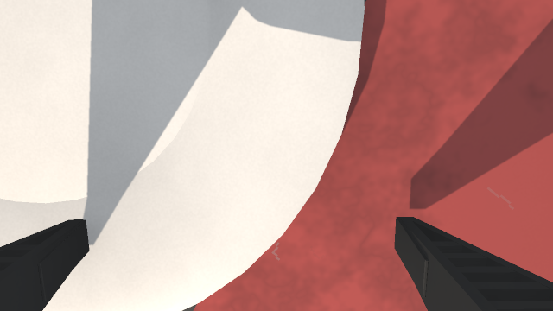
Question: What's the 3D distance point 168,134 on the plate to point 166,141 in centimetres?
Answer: 0.2 cm.

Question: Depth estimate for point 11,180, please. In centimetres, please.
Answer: 14 cm.

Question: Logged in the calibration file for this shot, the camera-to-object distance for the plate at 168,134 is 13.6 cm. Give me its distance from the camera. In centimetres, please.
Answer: 13.6 cm.

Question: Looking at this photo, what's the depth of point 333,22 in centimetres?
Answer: 11.8 cm.

